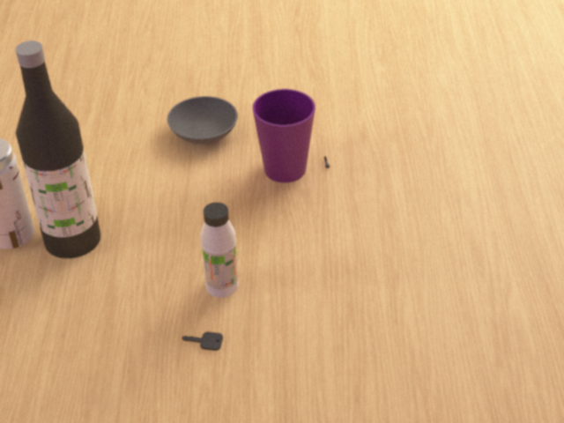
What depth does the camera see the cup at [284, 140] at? It's 1.306 metres away.
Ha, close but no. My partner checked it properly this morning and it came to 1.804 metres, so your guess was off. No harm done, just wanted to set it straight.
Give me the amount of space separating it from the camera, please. 1.804 metres.
